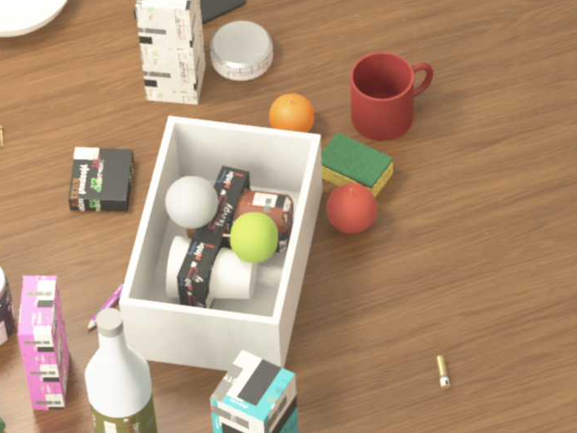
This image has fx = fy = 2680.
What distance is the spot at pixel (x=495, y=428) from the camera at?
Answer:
3.33 m
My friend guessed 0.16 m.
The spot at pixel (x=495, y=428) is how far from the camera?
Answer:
3.33 m
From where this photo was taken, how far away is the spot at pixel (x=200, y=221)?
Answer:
3.39 m
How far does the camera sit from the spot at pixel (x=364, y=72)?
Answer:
3.61 m
